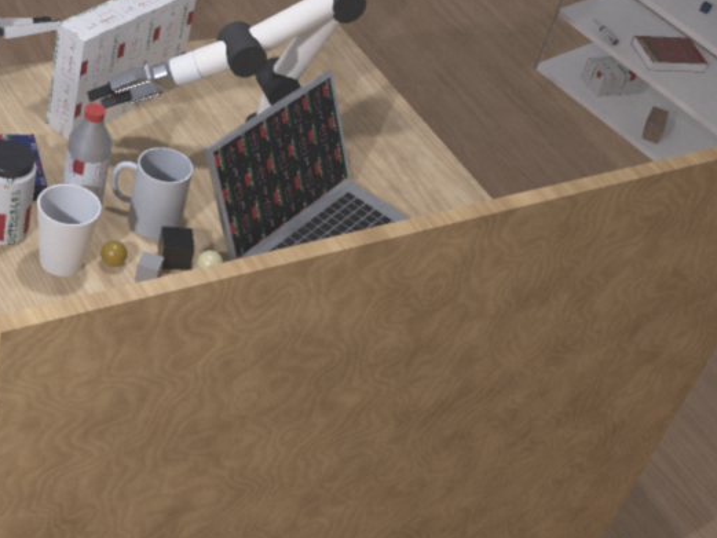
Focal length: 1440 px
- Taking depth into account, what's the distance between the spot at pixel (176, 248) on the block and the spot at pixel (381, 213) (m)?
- About 0.39 metres
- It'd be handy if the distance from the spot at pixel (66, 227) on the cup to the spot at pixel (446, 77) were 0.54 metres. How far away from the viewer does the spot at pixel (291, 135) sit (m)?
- About 2.28 metres
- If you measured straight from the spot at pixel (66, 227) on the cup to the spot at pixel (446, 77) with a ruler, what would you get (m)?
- About 1.99 metres
